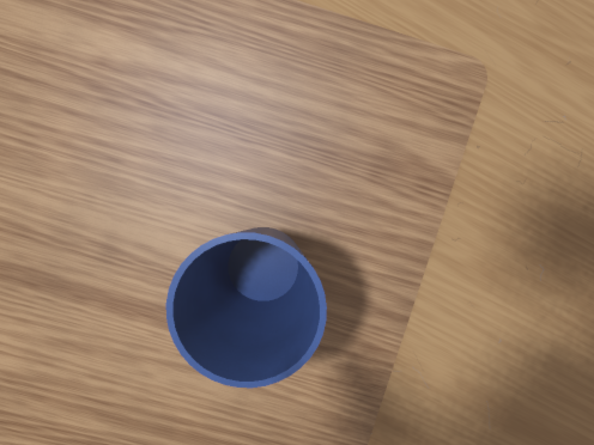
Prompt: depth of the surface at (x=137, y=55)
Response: The camera is 0.351 m from the surface at (x=137, y=55).

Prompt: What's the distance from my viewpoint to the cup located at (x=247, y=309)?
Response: Around 0.344 m.

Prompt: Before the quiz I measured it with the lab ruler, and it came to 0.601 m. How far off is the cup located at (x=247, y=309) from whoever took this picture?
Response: It's 0.601 m away.

